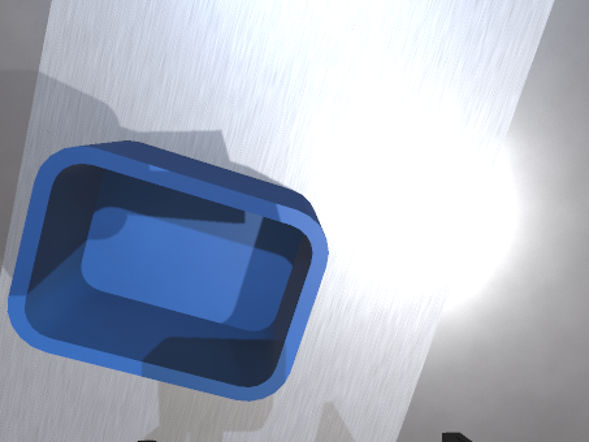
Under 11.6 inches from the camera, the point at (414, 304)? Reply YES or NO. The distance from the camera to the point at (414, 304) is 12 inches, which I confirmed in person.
NO.
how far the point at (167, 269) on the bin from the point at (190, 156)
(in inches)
2.7 inches
